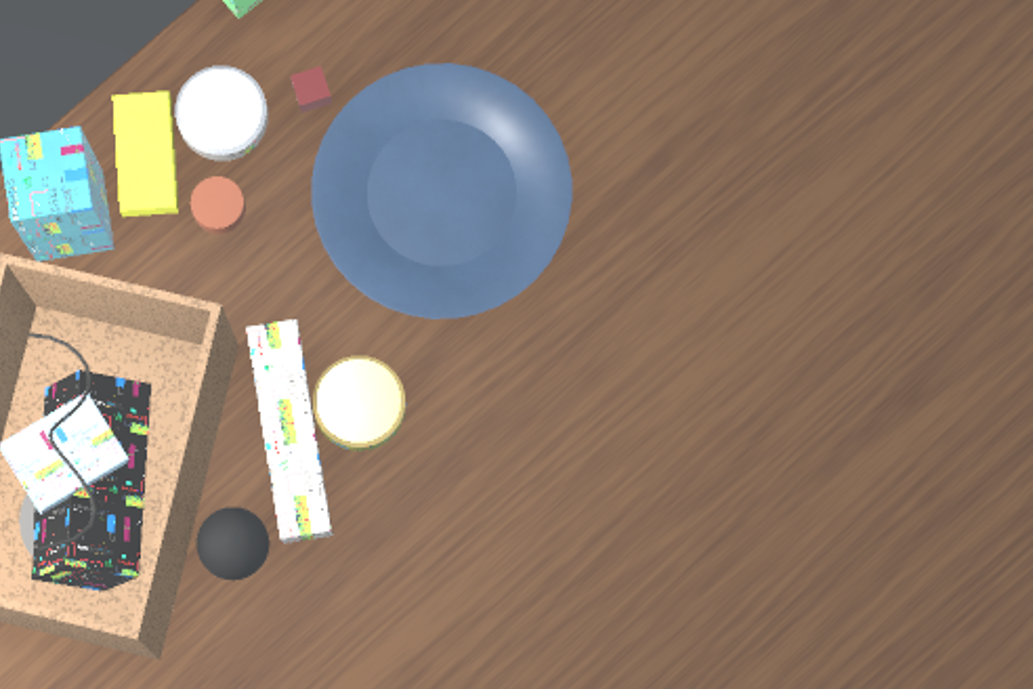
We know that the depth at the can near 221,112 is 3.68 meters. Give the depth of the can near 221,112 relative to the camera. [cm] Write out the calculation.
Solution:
Depth ≈ 368.0 cm (as stated)
No estimate is needed, so the answer is 368.0 cm.
